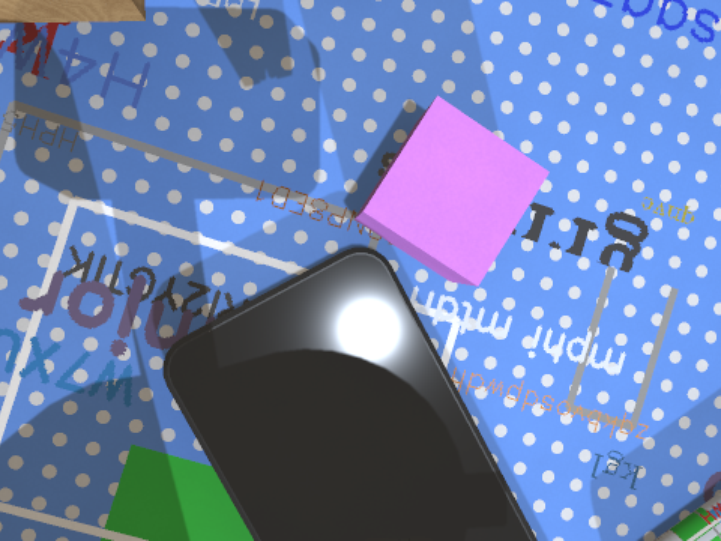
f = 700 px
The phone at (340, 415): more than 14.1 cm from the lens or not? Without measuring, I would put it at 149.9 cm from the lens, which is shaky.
Yes
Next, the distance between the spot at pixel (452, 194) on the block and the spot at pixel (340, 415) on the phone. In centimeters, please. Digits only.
6.8
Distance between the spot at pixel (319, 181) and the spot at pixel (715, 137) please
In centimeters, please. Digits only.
12
